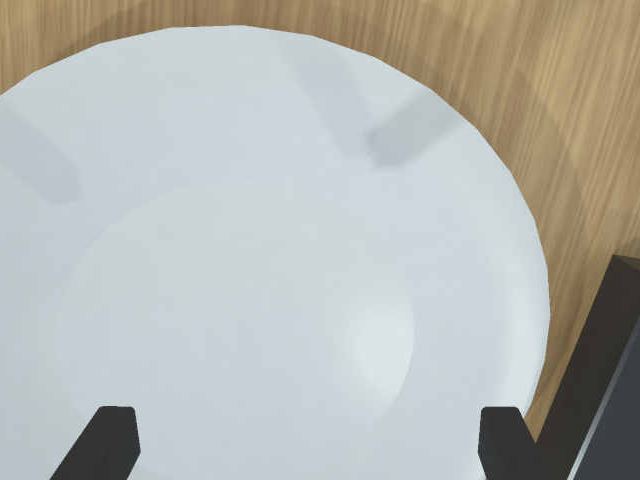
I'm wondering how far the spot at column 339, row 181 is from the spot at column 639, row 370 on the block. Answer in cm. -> 14.8 cm
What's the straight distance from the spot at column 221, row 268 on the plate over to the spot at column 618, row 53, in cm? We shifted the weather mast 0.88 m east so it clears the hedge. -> 17.4 cm
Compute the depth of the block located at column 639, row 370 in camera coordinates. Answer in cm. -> 23.1 cm
